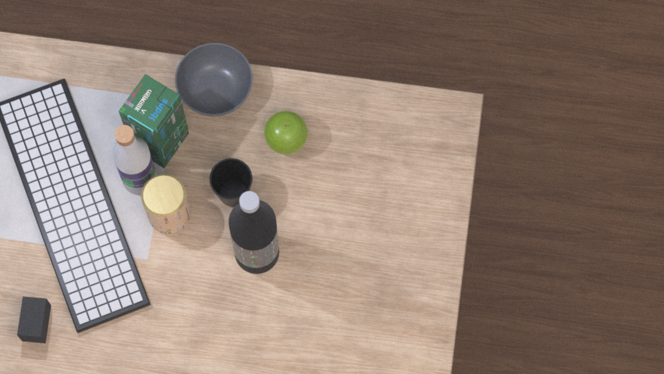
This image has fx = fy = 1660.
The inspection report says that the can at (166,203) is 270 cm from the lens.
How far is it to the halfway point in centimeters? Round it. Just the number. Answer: 135
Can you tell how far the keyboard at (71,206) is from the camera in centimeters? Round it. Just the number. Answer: 280
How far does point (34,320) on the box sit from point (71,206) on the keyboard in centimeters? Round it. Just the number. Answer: 21
